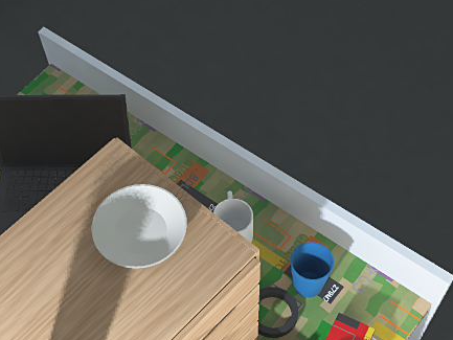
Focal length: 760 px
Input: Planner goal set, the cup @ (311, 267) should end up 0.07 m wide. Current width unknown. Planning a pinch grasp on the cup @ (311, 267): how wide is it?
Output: 0.08 m
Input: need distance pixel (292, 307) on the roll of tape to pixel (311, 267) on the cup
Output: 0.1 m
